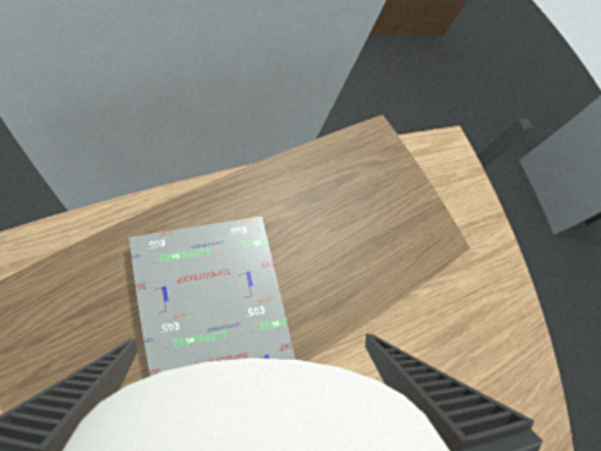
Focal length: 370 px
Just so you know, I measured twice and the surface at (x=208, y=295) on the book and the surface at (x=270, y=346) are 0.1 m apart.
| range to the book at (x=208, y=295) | 0.448 m |
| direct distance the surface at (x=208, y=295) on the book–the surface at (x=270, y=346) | 0.1 m |
